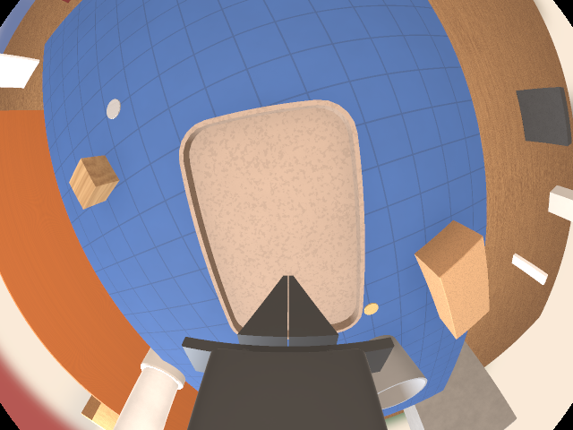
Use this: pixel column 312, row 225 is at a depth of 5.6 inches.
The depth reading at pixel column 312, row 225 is 5.6 inches.
